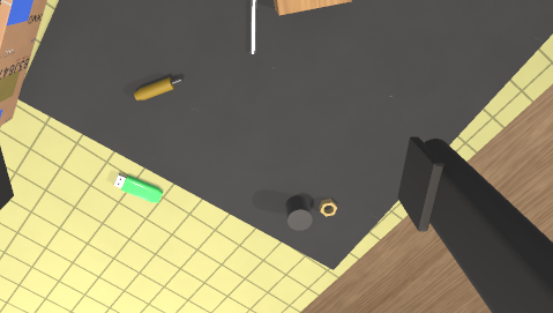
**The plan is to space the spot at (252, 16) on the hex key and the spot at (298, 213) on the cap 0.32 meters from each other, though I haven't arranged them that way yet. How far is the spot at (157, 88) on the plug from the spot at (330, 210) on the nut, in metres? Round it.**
0.22

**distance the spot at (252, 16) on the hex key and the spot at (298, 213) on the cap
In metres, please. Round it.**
0.2

